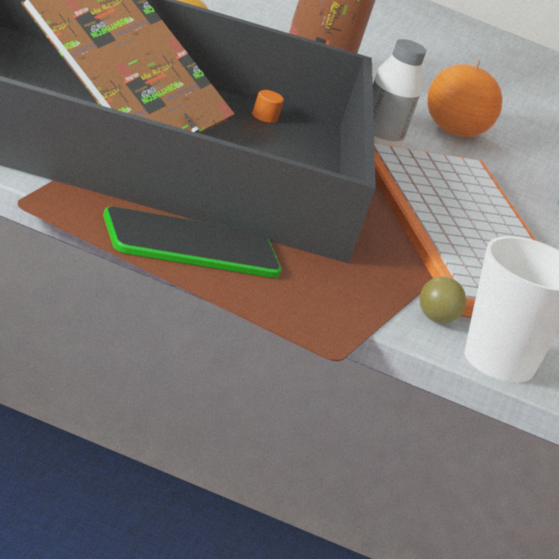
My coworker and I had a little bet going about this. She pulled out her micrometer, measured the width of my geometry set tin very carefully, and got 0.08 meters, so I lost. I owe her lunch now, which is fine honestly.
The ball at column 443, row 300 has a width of 0.04 meters.
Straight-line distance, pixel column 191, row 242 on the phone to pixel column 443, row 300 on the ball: 0.22 meters.
